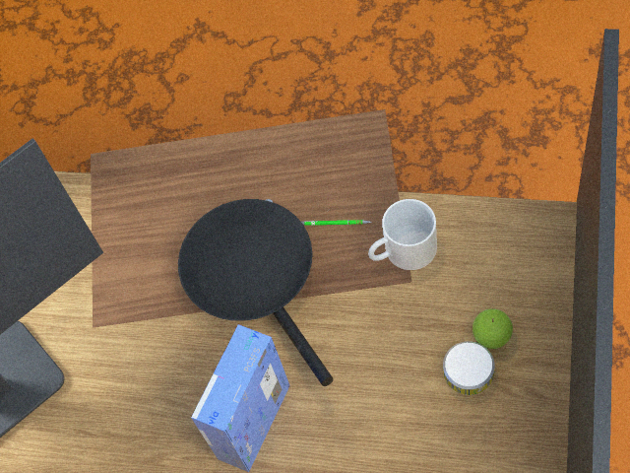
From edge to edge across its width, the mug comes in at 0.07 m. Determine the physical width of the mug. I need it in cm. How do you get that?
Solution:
Physical span ≈ 7.0 cm (given)
Answer: 7.0 cm
